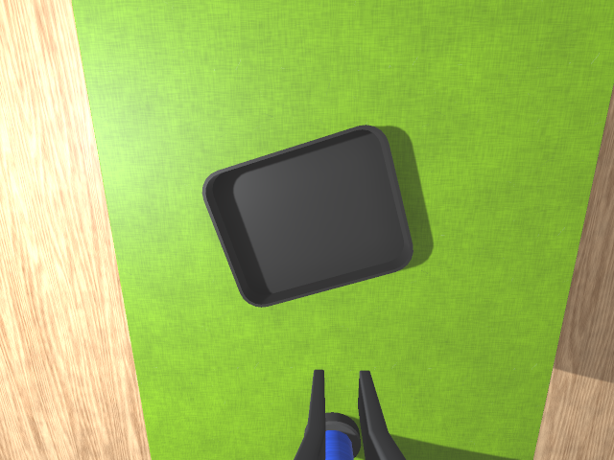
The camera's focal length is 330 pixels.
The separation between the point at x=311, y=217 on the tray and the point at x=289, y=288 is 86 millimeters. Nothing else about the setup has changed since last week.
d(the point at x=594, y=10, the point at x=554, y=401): 1080 millimeters
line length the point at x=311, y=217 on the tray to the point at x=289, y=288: 86 millimeters
